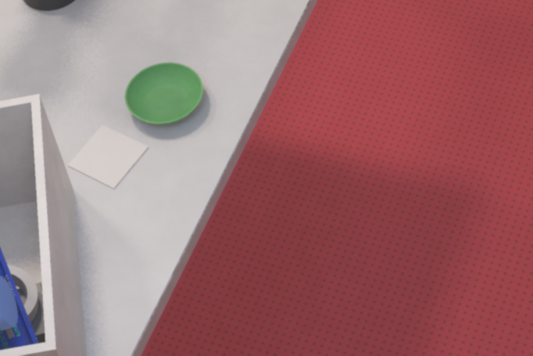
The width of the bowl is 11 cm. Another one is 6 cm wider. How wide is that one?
17 cm.
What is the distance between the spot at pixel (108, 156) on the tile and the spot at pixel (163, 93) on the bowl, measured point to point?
13 cm.
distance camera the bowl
203 cm.
